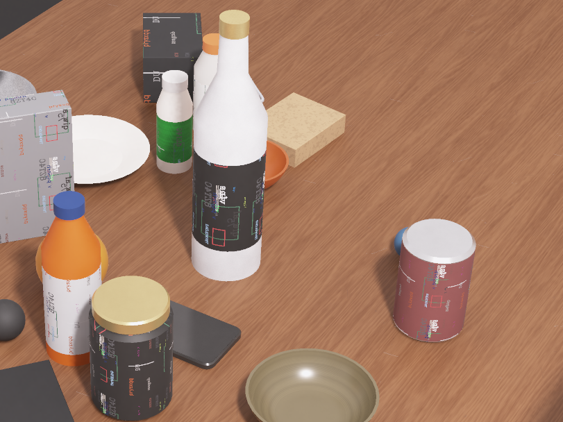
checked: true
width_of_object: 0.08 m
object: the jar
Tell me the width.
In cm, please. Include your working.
Physical span ≈ 8.0 cm (as stated)
There's nothing to calculate: the width is 8.0 cm.
